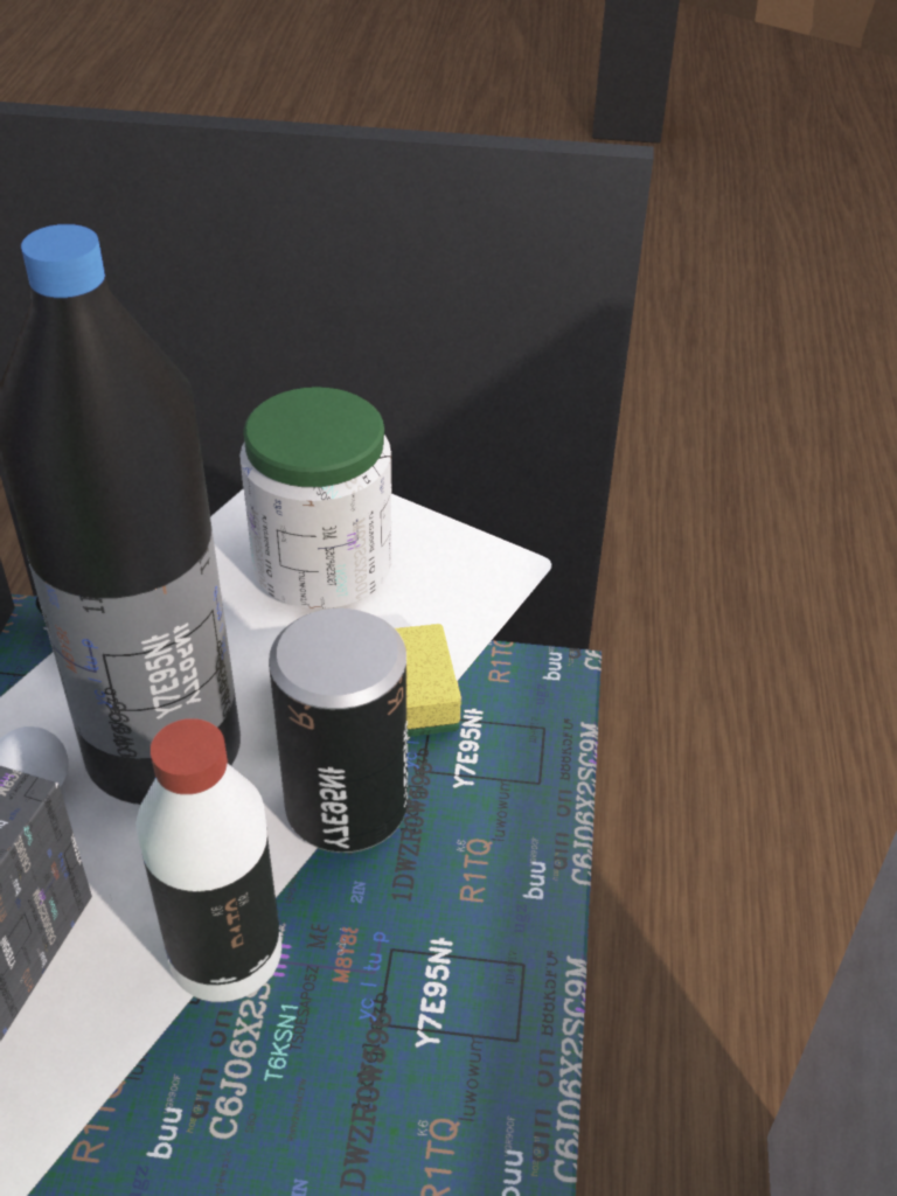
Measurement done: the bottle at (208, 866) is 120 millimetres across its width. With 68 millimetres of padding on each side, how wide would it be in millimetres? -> 256
